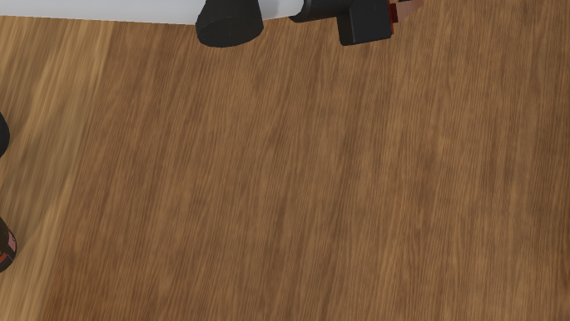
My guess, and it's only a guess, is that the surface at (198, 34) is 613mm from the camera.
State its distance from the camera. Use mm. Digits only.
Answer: 809
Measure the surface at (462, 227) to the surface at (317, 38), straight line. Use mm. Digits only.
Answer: 562
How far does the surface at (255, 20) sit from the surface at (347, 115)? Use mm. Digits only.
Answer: 1371
